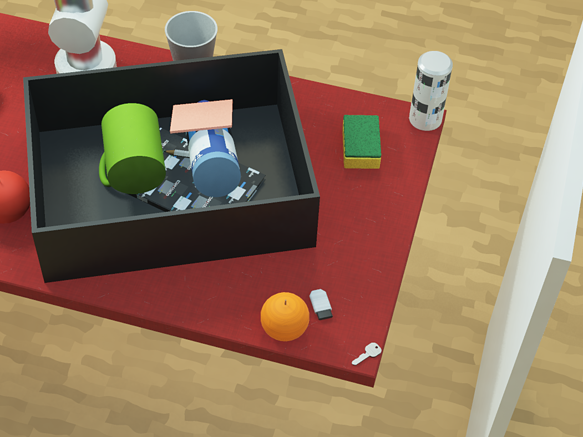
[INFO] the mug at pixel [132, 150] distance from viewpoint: 1.65 m.
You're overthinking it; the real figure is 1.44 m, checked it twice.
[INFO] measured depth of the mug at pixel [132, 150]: 1.44 m.
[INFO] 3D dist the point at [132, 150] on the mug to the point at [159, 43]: 1.06 m.
